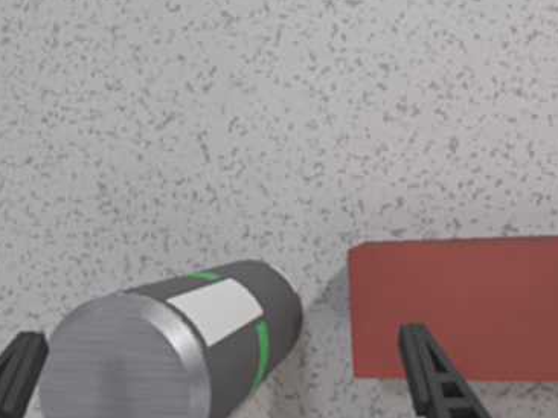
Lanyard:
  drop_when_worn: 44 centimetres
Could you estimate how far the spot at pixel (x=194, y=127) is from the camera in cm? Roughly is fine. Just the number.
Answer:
30
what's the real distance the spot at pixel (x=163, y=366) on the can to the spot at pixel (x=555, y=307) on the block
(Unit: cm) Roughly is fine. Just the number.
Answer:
13
